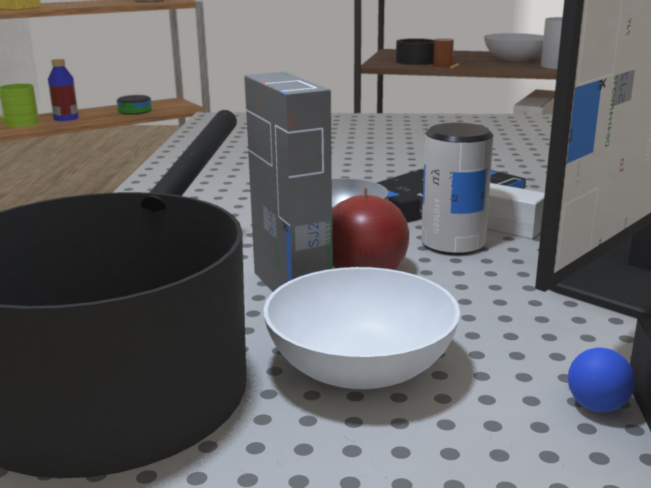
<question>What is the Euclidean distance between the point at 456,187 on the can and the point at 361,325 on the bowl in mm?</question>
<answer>198</answer>
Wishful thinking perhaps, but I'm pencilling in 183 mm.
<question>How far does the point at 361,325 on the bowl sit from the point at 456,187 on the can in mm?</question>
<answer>198</answer>
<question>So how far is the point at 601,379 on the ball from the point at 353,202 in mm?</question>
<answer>283</answer>
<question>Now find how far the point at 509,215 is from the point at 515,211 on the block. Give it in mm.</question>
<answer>8</answer>
